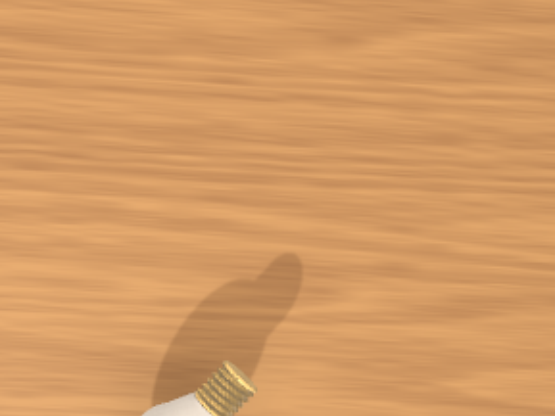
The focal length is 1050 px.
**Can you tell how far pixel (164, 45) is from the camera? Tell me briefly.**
It's about 26.9cm away.

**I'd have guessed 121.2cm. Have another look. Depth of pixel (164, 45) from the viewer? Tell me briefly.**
Looks like 26.9cm.

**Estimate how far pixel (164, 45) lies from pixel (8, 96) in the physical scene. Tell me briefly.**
Approximately 4.2cm.

